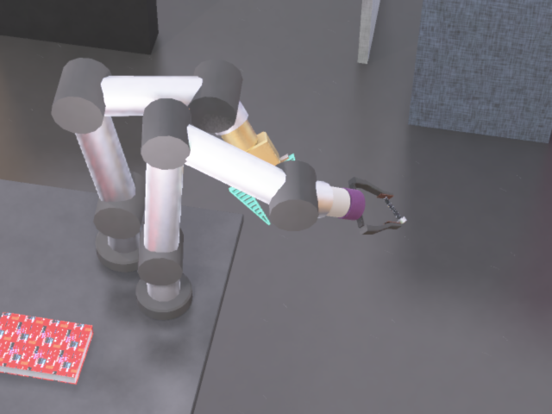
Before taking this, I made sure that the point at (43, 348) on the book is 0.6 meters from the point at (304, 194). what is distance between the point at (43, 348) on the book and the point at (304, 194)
0.6 meters

